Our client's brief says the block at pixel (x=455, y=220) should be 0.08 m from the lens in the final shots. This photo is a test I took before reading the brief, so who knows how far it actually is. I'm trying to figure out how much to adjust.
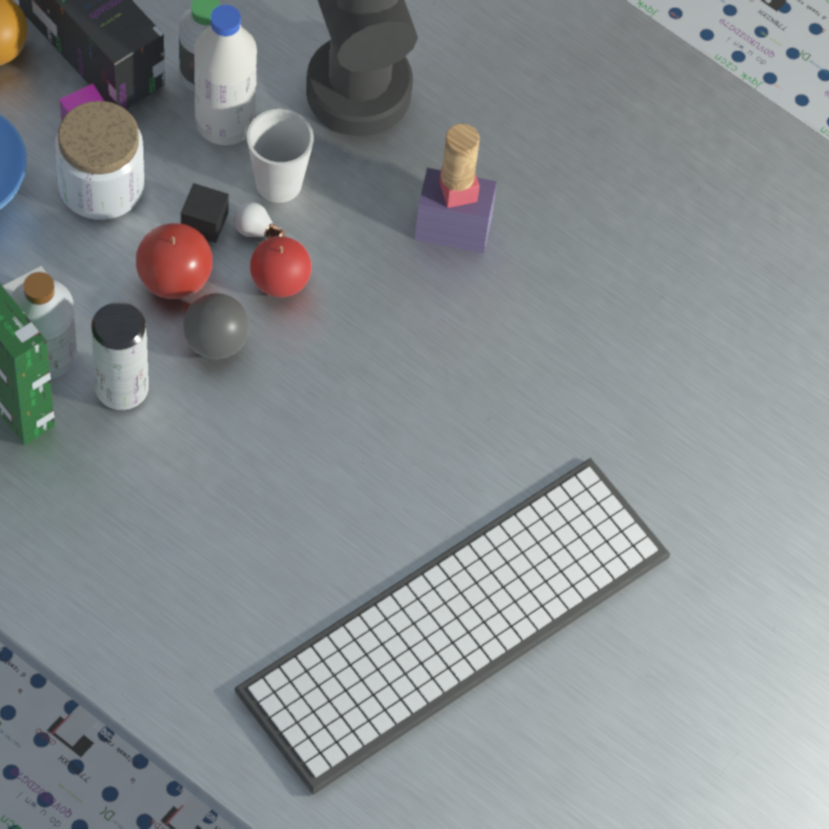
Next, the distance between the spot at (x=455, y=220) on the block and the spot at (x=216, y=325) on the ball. ~0.28 m.
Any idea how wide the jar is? ~0.09 m.
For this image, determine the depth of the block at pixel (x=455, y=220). ~3.27 m.
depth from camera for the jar ~3.21 m.
